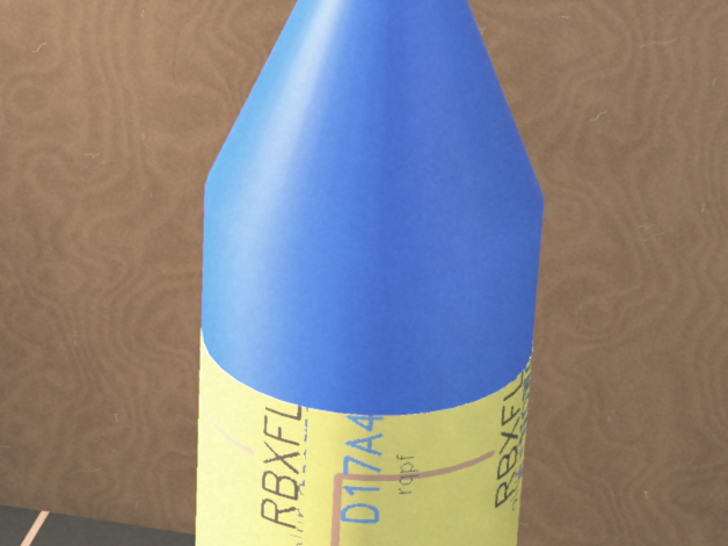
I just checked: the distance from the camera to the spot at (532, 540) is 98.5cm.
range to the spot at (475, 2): 90.9cm
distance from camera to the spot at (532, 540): 98.5cm
